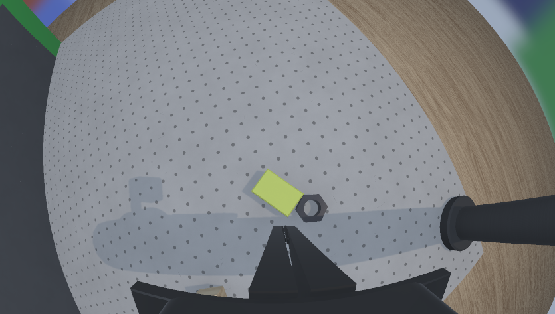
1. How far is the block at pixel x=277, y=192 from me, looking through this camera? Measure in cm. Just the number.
22.8
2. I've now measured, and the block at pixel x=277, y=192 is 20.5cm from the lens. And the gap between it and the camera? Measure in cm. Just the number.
20.5
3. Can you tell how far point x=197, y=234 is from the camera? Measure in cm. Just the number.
21.4
